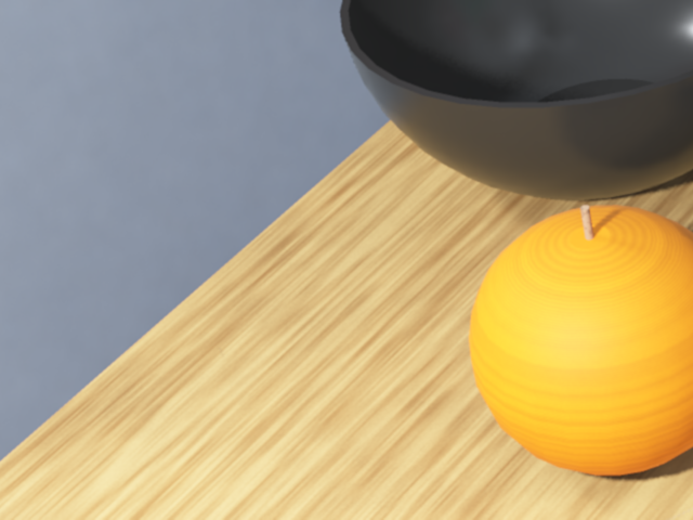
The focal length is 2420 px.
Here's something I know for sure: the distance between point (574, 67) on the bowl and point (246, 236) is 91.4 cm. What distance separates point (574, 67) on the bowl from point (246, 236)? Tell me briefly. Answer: 91.4 cm
